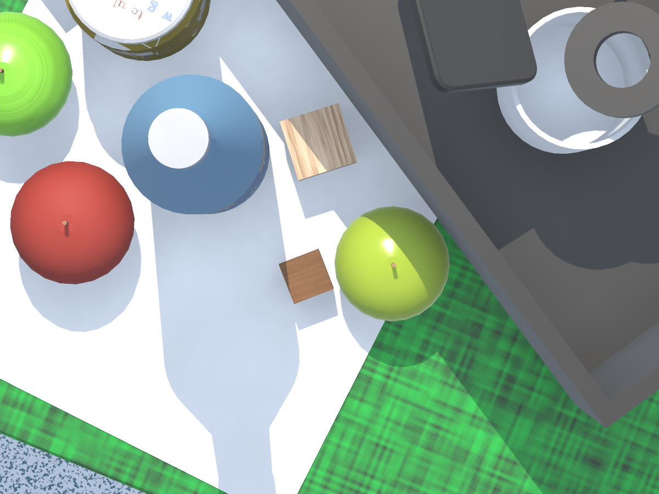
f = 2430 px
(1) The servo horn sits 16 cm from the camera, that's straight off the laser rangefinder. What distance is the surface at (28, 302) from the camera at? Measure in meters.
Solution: 1.51 metres.
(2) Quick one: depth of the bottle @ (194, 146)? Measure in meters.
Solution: 1.2 metres.
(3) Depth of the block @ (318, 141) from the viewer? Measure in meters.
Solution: 1.47 metres.
